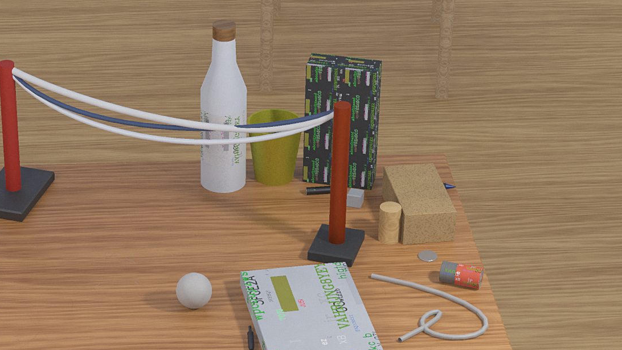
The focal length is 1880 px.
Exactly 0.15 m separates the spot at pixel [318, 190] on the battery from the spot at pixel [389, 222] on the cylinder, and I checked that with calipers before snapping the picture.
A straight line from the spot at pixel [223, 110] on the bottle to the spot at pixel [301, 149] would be 1.42 m long.
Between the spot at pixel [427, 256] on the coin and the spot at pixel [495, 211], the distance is 1.31 m.
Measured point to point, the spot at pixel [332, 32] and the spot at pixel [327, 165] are 1.86 m apart.
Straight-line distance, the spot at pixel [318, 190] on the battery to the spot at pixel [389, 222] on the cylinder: 0.15 m.
